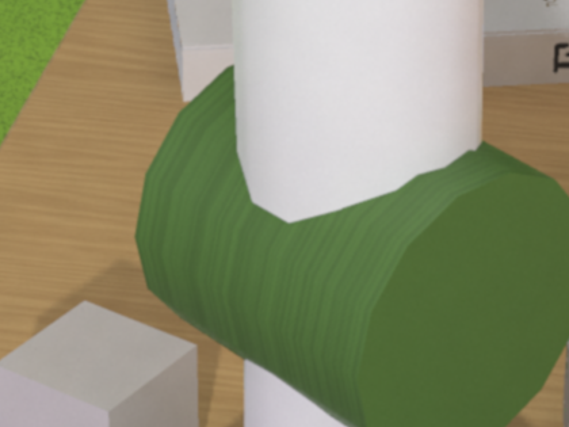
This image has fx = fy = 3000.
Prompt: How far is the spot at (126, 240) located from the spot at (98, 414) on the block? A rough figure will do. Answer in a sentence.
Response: It comes to 15 centimetres.

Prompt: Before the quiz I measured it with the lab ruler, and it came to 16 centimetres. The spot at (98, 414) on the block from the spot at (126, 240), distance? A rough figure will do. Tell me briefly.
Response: Based on your figure, 16 centimetres.

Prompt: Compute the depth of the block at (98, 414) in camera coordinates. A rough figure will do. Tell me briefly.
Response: 82 centimetres from the camera.

